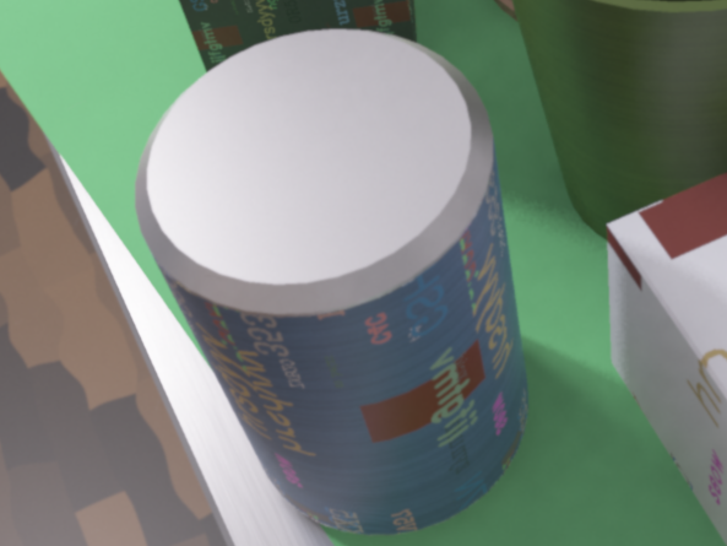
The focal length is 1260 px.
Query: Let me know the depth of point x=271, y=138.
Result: Approx. 10 in.
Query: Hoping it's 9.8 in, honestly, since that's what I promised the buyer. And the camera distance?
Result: Approx. 10 in.
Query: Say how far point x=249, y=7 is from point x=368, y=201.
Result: Approx. 6.6 in.
